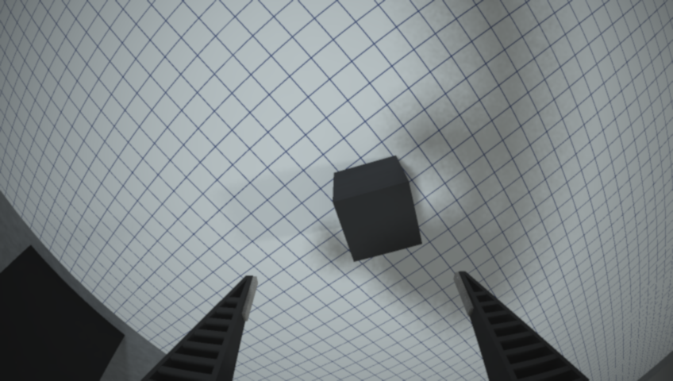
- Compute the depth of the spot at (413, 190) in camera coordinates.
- Roughly 22.8cm
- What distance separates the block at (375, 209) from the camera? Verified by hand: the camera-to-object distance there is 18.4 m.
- I think there's been a mix-up: it looks like 18.4cm, not 18.4 m.
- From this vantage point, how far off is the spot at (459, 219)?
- Roughly 23.9cm
